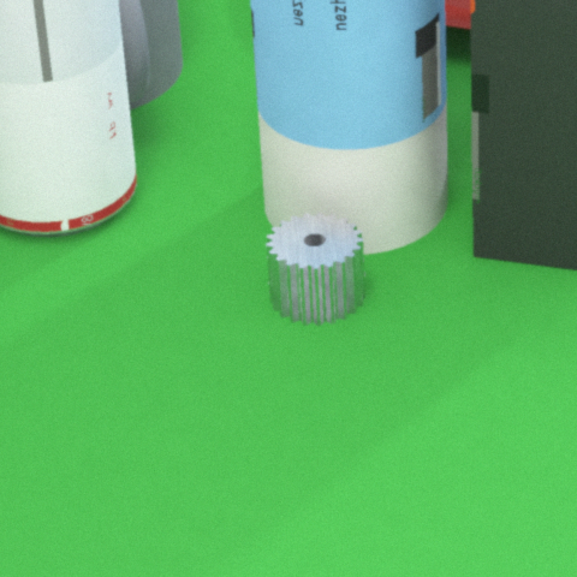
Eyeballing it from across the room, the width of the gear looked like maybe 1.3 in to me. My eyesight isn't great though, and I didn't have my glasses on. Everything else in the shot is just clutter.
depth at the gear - 30.8 in.
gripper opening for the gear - 1.2 in.
